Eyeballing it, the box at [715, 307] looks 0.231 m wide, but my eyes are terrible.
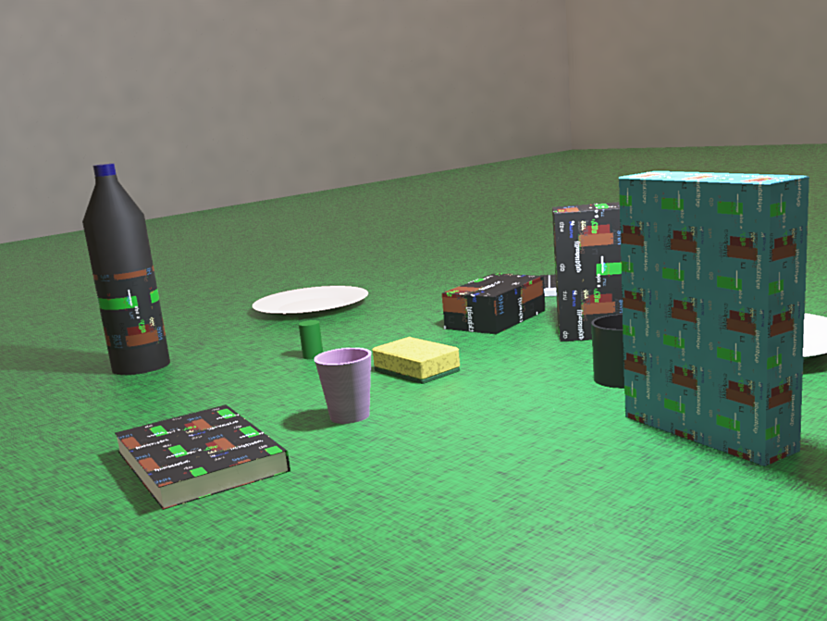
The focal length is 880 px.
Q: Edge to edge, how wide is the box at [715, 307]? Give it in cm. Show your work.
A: Depth ≈ 89.4 cm
Edges: (623, 316), (804, 321)
Size in the image = √((804 − 623)² + (321 − 316)²) = 181 px
Actual size = depth × size in the image ÷ focal length = 89.4 × 181 ÷ 880 = 18.4 cm
